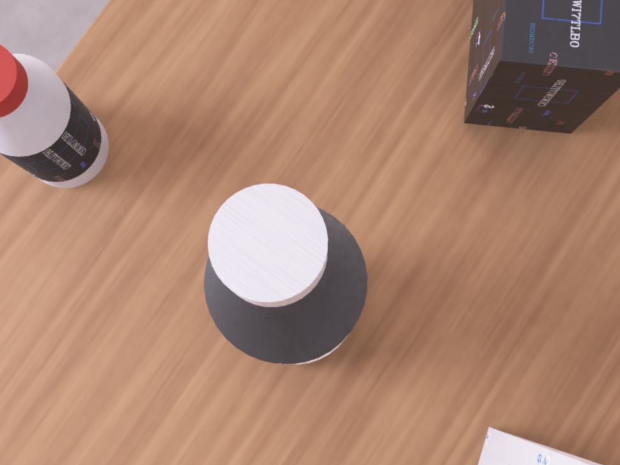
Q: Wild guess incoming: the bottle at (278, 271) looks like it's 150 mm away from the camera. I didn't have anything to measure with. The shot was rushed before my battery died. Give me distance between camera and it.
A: approx. 196 mm
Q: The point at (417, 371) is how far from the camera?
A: approx. 418 mm
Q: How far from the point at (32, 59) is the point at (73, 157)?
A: approx. 56 mm
